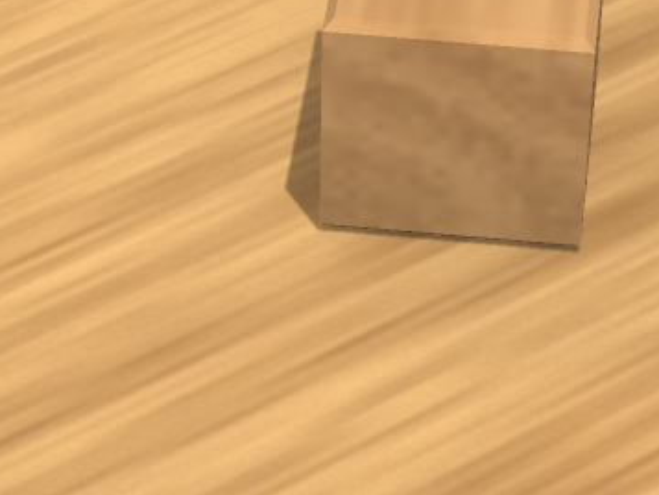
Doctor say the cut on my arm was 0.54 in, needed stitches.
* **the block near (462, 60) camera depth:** 17 in
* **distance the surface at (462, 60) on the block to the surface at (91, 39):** 2.8 in
